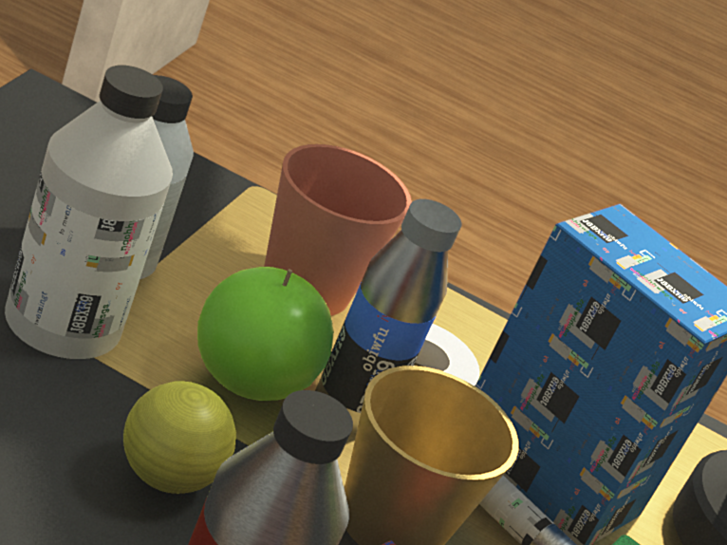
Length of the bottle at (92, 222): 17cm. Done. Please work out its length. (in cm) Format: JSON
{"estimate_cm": 17}
